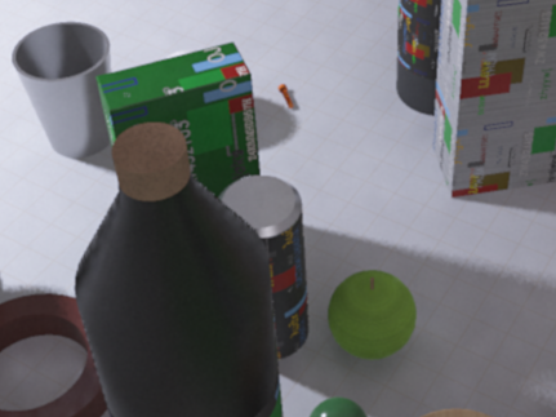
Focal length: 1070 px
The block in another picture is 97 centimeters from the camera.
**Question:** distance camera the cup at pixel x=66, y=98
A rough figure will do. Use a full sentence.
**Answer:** The cup at pixel x=66, y=98 sits 83 centimeters from the camera.

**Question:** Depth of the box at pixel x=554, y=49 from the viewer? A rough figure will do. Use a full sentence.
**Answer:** The box at pixel x=554, y=49 has a depth from the camera of 74 centimeters.

